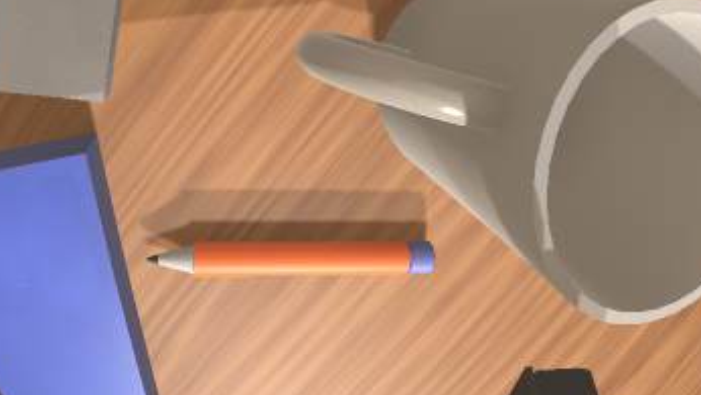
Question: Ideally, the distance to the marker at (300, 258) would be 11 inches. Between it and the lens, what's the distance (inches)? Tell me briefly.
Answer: It's about 8.4 inches away.

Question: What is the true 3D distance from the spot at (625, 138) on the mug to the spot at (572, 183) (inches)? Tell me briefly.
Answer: It comes to 0.9 inches.

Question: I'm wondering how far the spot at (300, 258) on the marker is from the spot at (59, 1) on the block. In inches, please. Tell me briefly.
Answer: It's about 4.3 inches.

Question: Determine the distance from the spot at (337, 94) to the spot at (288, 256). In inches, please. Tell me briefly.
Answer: Straight line: 2.2 inches.

